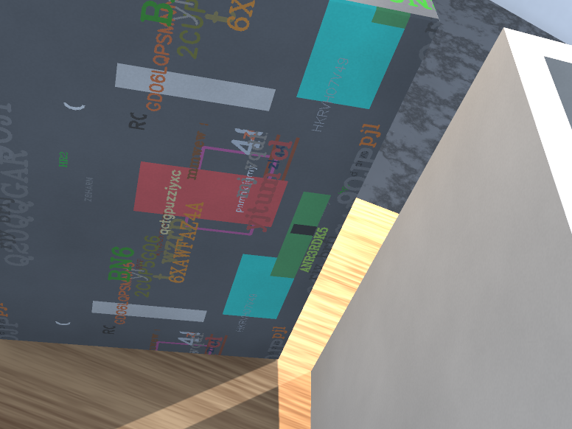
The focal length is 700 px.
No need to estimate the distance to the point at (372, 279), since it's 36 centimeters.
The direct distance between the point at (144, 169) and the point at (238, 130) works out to 4.7 centimeters.
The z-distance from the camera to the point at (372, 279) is 36 centimeters.
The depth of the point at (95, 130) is 29.6 centimeters.
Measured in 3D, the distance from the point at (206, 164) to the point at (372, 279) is 10.8 centimeters.
